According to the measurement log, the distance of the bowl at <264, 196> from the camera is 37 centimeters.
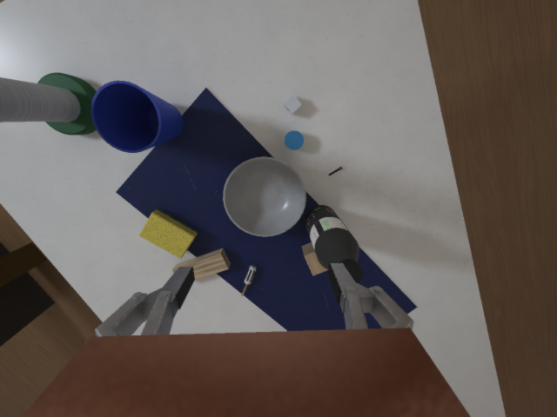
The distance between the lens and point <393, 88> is 33.2 centimeters.
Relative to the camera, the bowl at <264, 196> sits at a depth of 37 centimeters.
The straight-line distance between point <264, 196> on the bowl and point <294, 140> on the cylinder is 9.5 centimeters.
